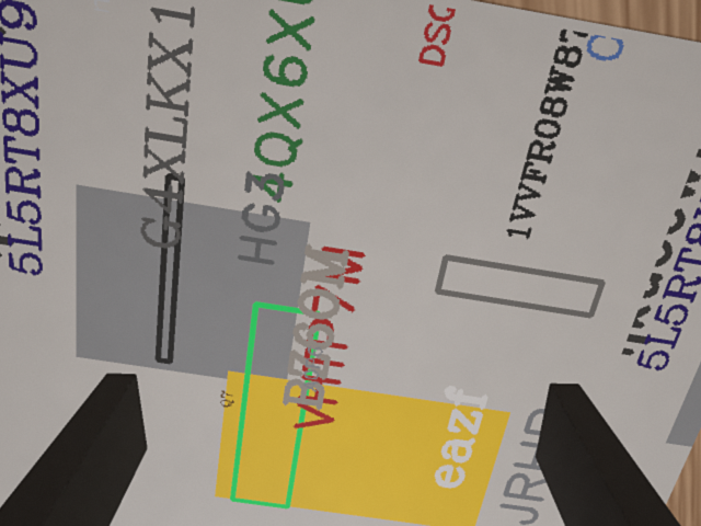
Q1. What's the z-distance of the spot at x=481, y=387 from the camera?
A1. Somewhere near 17.7cm.

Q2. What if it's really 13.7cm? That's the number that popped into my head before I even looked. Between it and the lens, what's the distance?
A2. Estimated at 17.7cm.

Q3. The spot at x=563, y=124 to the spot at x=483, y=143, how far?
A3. I'd say 2.2cm.

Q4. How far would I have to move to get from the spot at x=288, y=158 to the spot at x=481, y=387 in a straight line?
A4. approx 9.4cm

